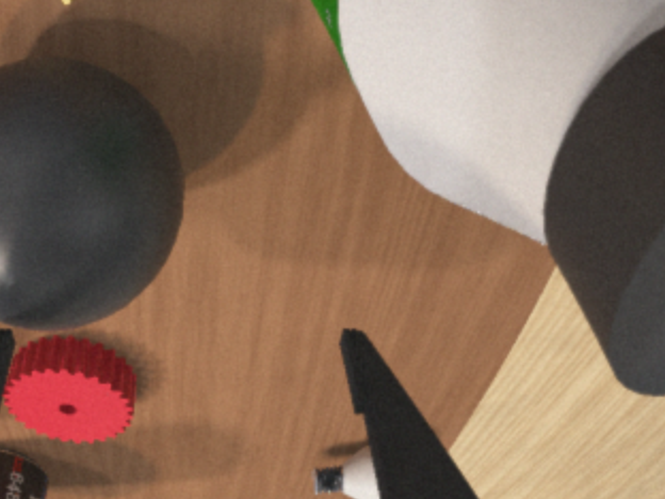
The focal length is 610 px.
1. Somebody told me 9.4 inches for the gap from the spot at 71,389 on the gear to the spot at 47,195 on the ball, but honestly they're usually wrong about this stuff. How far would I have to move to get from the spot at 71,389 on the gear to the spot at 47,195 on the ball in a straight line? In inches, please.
approx. 5.1 inches
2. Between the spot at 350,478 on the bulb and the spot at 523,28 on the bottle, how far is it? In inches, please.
approx. 10.2 inches
